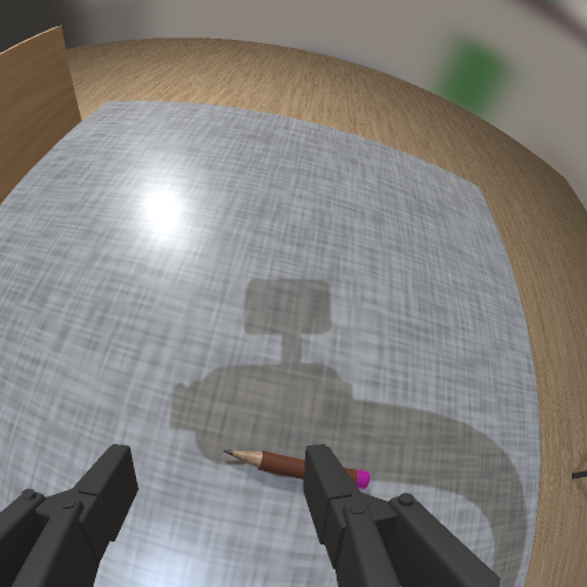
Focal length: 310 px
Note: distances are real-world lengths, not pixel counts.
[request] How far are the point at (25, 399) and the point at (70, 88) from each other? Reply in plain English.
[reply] Somewhere around 58.2 centimeters.
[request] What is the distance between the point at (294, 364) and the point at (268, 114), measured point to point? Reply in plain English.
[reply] Straight line: 41.7 centimeters.
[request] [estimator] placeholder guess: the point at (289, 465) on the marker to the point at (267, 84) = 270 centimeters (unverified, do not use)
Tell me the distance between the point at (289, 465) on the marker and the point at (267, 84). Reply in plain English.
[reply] Straight line: 274.7 centimeters.
